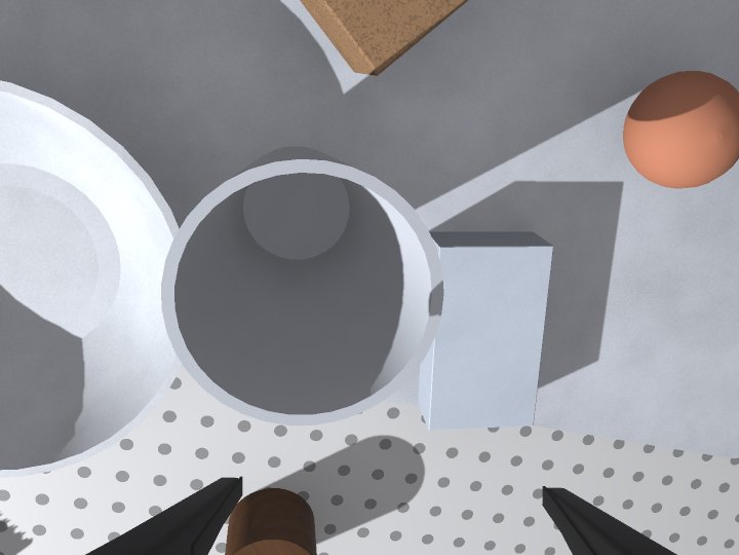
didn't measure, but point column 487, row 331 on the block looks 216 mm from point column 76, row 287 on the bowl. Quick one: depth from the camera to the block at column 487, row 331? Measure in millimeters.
Around 264 mm.
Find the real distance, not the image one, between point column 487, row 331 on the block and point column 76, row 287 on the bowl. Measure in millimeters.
My estimate is 160 mm.
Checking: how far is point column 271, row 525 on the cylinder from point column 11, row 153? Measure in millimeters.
My estimate is 174 mm.
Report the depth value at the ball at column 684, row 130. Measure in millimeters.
Maybe 232 mm.
